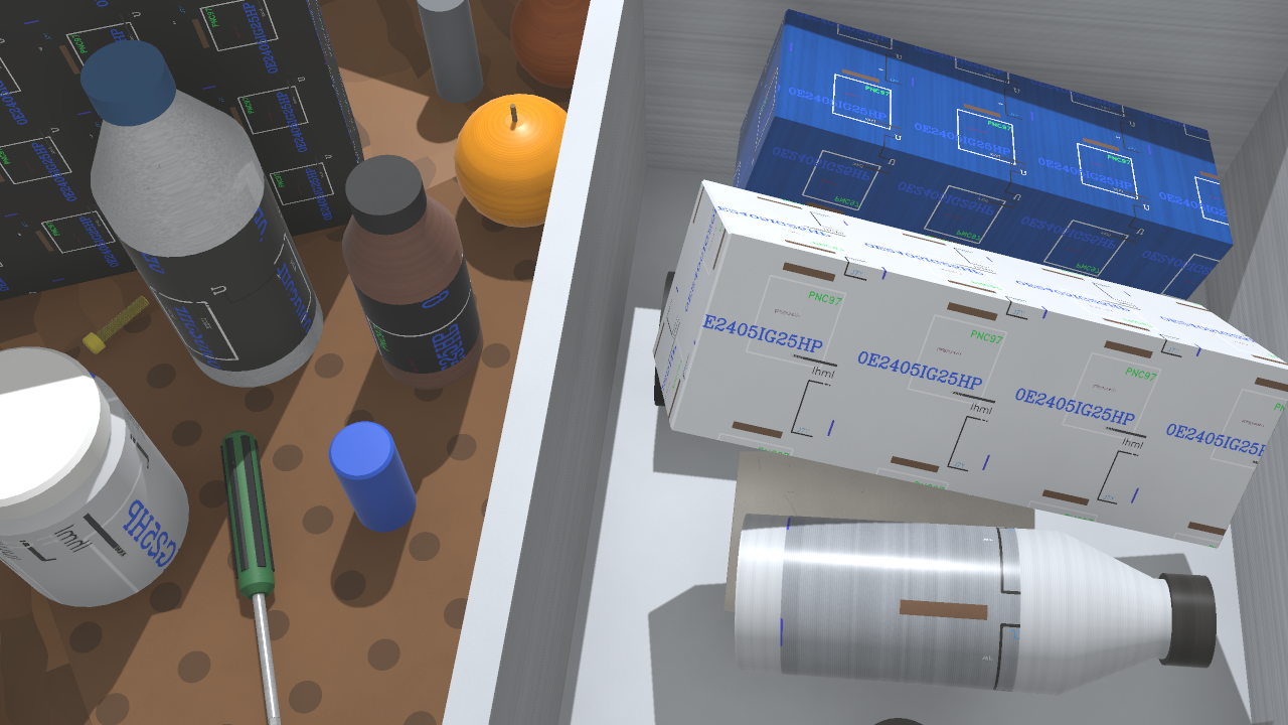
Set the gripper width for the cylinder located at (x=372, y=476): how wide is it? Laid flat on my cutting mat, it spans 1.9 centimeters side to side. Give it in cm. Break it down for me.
Real span = 1.9 cm (from the question)
Answer: 1.9 cm
